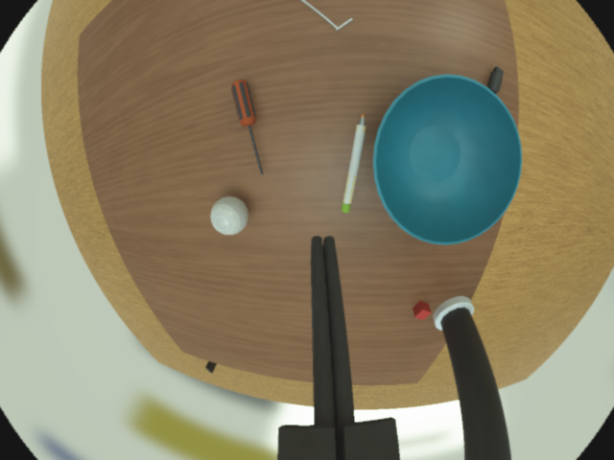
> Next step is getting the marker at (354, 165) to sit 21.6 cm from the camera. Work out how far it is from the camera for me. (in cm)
around 26.4 cm
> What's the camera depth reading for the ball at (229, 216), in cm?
around 28.5 cm
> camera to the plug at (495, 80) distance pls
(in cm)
around 16.2 cm
